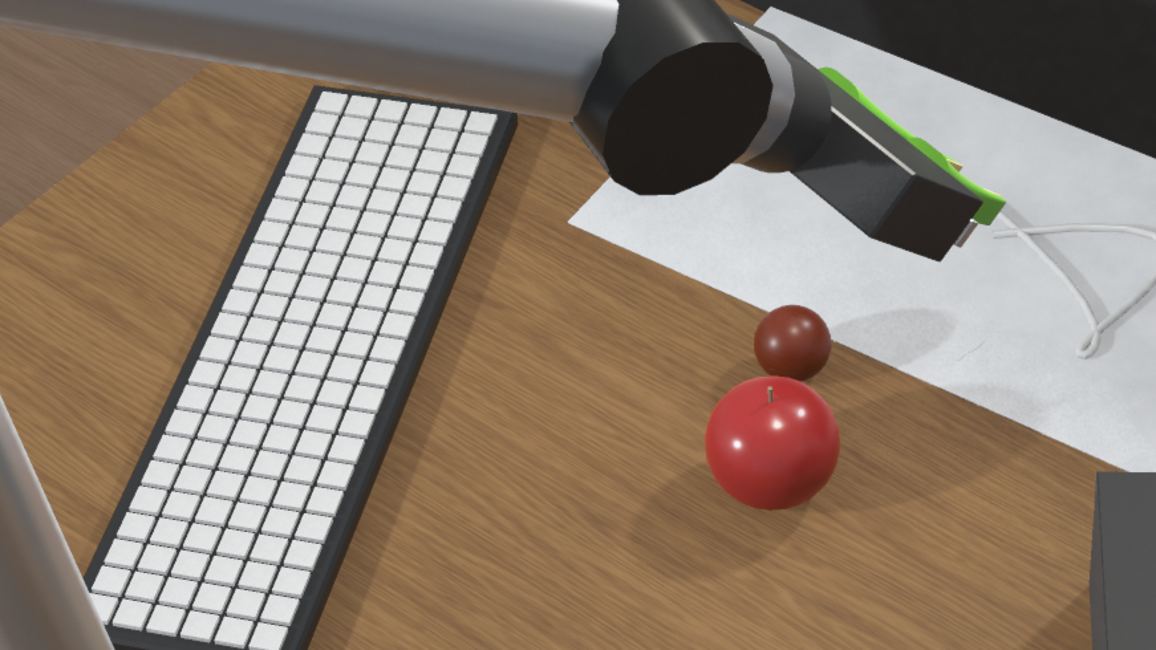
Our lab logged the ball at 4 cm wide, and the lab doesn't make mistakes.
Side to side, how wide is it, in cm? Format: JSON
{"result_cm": 4}
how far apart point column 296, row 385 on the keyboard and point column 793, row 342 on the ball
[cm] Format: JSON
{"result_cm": 27}
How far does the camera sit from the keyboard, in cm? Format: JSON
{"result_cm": 177}
